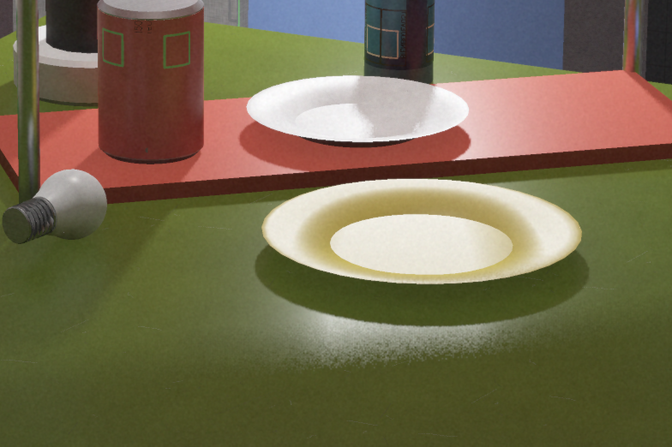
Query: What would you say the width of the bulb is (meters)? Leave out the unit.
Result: 0.04
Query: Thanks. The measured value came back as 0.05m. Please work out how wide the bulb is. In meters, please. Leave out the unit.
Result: 0.05
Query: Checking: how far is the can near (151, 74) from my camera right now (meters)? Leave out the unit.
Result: 3.11
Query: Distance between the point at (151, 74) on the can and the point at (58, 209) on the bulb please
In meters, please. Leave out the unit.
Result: 0.2
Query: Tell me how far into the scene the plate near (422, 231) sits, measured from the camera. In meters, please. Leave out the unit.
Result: 3.01
